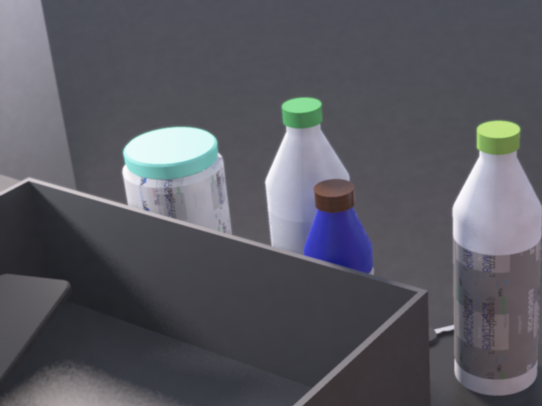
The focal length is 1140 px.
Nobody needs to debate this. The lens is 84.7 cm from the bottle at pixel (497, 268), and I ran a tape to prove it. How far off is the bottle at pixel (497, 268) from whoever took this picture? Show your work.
Distance ≈ 84.7 cm (as stated)
So the depth is 84.7 cm.
